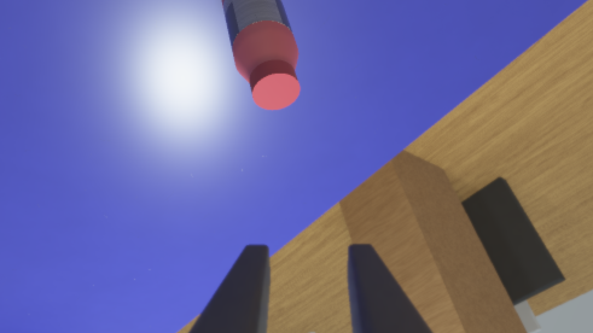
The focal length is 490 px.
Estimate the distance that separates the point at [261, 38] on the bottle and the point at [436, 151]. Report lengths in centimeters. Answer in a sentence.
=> That's roughly 193.3 cm.
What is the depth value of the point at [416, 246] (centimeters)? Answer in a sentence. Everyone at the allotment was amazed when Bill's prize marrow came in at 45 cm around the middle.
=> The point at [416, 246] sits about 171.4 cm away.
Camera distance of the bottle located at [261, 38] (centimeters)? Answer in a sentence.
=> Its depth is about 30.6 cm.
